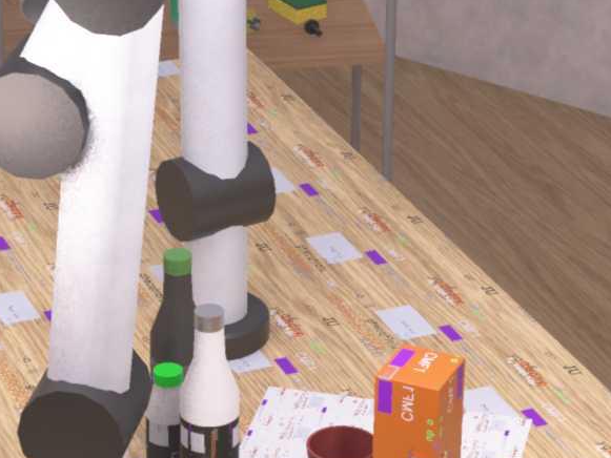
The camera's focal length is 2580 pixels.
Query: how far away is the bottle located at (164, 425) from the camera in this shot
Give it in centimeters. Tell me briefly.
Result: Roughly 266 centimetres from the viewpoint.
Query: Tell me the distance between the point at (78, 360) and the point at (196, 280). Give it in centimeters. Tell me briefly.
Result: Estimated: 48 centimetres.
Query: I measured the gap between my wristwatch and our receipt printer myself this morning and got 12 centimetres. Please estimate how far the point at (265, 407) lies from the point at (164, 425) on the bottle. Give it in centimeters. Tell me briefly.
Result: Roughly 21 centimetres in a straight line.
